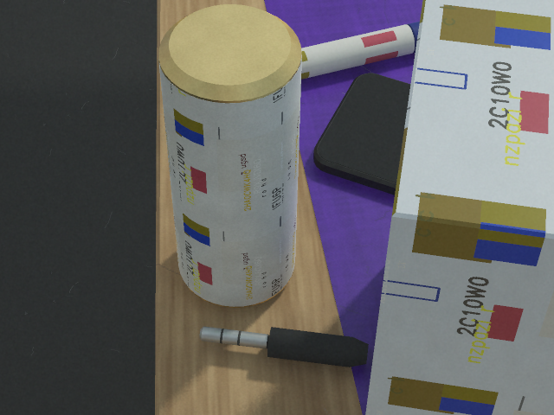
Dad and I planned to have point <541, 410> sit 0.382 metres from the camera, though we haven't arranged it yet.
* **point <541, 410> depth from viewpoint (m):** 0.309
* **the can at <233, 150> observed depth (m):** 0.418
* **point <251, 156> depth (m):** 0.422
